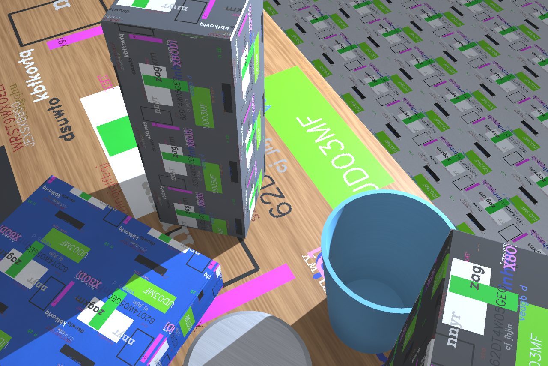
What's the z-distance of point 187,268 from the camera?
393 millimetres.
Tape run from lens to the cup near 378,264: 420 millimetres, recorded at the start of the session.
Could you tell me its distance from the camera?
420 millimetres.
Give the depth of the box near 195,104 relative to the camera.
344 millimetres.
